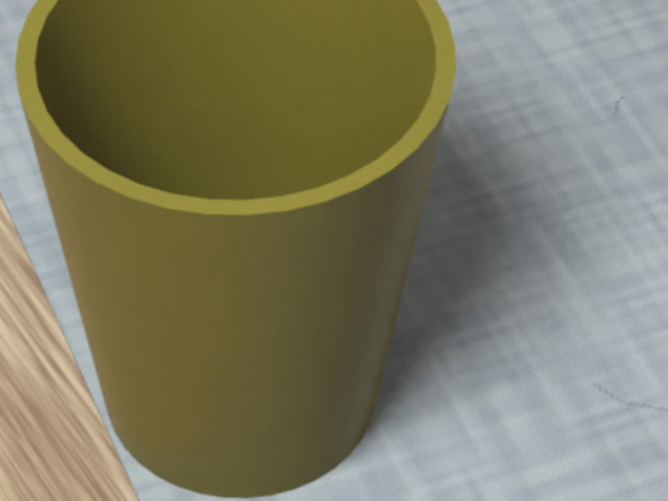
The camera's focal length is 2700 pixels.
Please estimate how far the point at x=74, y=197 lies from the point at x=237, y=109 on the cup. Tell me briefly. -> About 2.4 inches.
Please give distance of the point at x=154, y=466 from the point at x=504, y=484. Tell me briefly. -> Estimated: 2.3 inches.
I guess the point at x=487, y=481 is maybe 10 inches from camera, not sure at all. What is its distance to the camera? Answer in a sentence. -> The point at x=487, y=481 sits about 18.1 inches away.
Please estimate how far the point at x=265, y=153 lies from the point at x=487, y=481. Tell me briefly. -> Roughly 2.7 inches in a straight line.
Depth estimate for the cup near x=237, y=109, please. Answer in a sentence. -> The depth is 18 inches.
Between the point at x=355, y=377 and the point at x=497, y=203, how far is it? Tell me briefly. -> Just about 2.9 inches.
